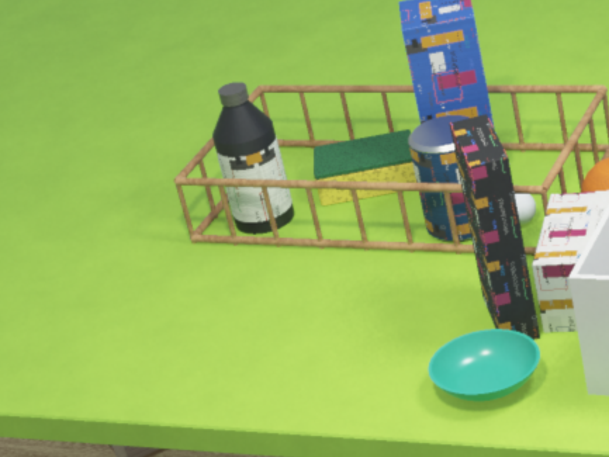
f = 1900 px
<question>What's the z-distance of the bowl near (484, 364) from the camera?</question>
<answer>170 centimeters</answer>
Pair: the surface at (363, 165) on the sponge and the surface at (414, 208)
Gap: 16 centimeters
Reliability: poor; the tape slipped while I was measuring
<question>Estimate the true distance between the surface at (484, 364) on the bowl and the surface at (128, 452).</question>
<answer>174 centimeters</answer>
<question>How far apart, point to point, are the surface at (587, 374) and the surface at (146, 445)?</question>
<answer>42 centimeters</answer>
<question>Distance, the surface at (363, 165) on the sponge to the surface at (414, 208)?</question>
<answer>7 centimeters</answer>
